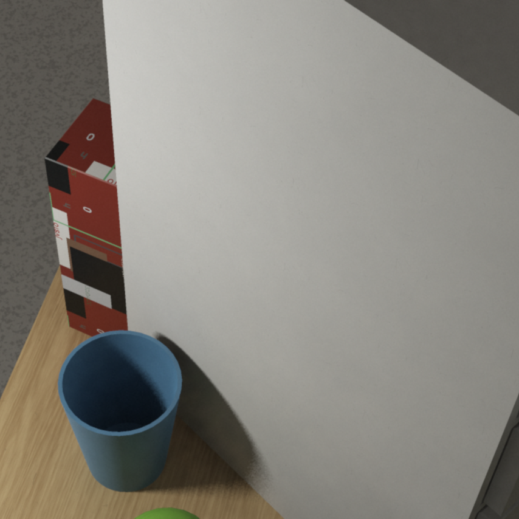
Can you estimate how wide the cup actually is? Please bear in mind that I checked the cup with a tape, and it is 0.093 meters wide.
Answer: 0.093 meters wide.
